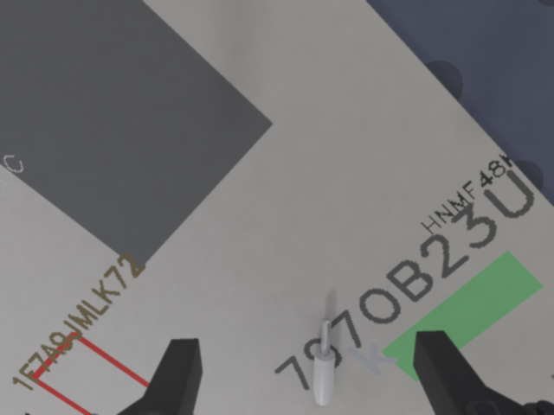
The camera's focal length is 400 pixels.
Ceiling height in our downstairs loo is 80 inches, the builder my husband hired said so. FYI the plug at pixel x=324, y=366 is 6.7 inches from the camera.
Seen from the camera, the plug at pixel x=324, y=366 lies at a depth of 6.7 inches.
